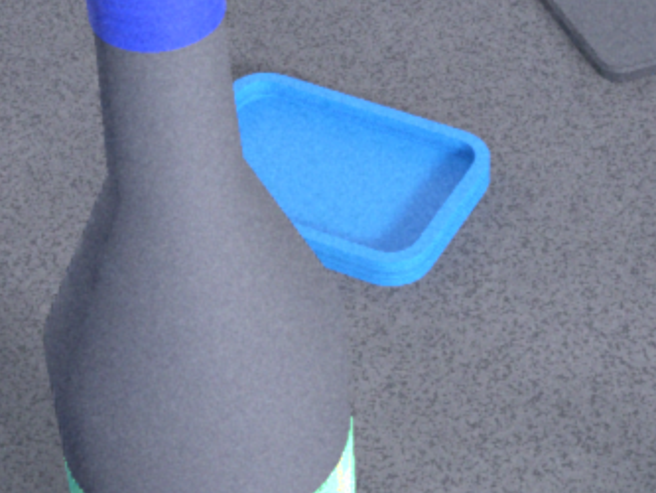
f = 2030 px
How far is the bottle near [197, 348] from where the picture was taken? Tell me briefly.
47.3 centimeters, roughly.

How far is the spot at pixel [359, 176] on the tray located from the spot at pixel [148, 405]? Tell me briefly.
It comes to 35.6 centimeters.

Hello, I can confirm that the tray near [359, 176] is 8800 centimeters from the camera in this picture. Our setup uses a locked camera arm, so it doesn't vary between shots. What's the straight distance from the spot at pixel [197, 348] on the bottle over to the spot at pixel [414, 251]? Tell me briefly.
Roughly 31.1 centimeters.

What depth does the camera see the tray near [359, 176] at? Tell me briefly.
That 8800 centimeters doesn't fit this picture. I'd estimate 82.4 centimeters.

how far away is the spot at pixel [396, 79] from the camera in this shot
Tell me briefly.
That's 87.4 centimeters.

